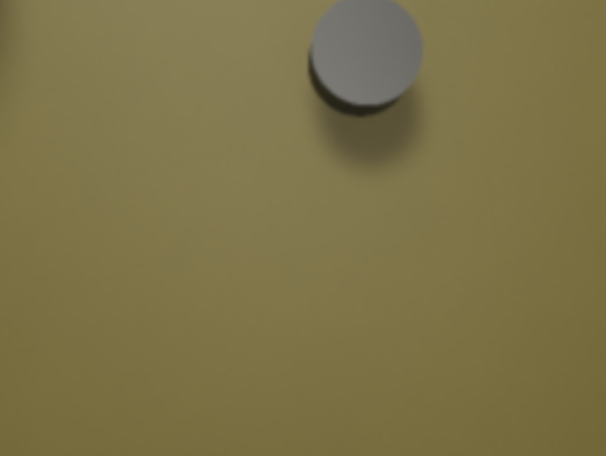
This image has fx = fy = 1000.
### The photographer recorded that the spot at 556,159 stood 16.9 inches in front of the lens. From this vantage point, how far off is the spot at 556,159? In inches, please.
Using the given value, 16.9 inches.

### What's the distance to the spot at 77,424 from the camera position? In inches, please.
The camera is 16.5 inches from the spot at 77,424.

